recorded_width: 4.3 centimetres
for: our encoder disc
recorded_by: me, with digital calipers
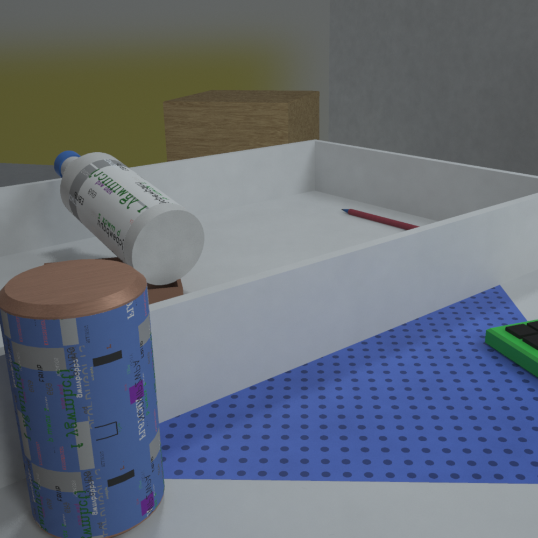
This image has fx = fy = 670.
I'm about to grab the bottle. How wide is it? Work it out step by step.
Depth ≈ 58.5 cm
Edge pixels: (100, 240), (149, 182)
Size in pixels = √((149 - 100)² + (240 - 182)²) = 76 px
Actual size = depth · size in pixels / focal length = 58.5 · 76 / 670 = 6.6 cm
